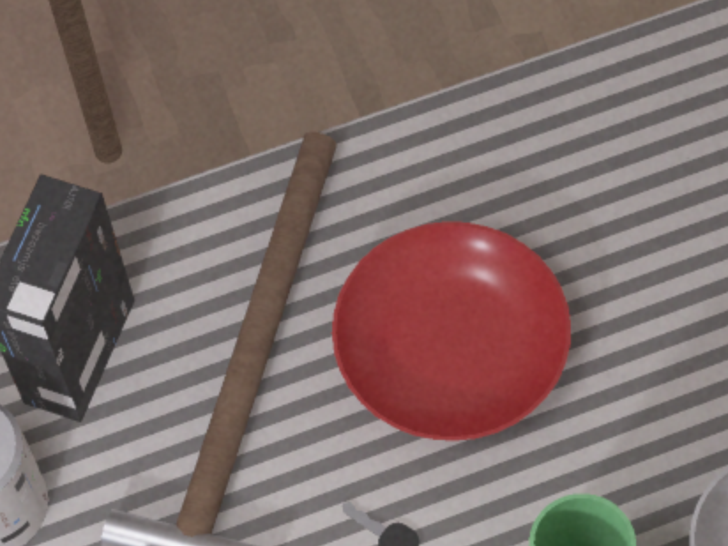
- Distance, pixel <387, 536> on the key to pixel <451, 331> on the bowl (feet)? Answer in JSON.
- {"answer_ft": 0.5}
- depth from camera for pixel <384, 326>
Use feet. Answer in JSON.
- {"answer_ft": 5.5}
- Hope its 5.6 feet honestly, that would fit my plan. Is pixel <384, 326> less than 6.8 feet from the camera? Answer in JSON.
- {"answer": true}
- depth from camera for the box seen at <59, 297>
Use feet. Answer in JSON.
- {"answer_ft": 5}
